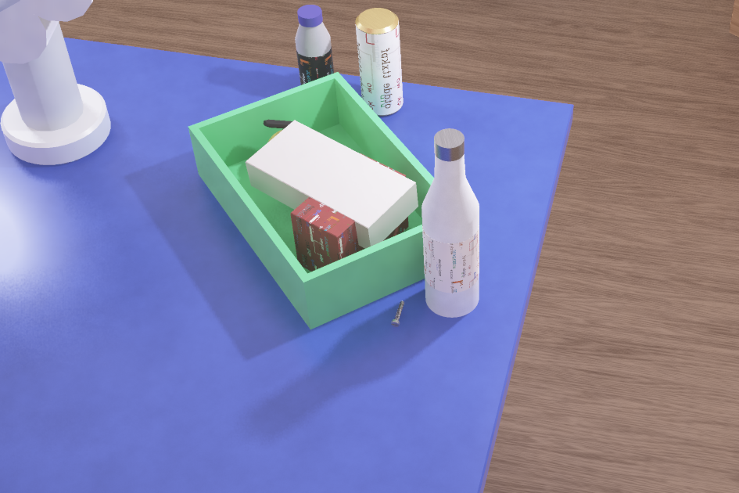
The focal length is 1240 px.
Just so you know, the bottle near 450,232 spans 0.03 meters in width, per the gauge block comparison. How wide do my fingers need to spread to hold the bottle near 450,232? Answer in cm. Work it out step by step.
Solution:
True size = 3.0 cm, as given
No estimate is needed, so the answer is 3.0 cm.
